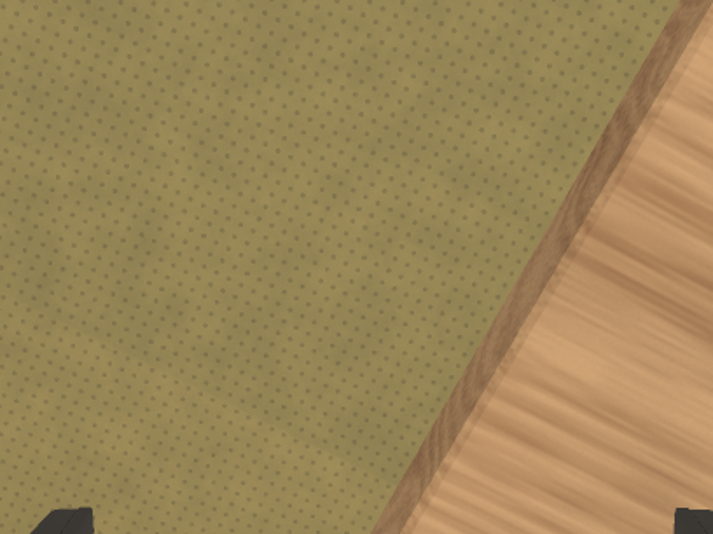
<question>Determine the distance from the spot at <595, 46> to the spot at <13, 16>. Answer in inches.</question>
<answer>28.1 inches.</answer>
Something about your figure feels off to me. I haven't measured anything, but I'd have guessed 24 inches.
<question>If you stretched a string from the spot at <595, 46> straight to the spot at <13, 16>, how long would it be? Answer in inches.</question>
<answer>28.1 inches.</answer>
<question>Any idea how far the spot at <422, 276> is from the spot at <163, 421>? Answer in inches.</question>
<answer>15.8 inches.</answer>
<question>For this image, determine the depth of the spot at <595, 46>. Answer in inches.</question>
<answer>42.9 inches.</answer>
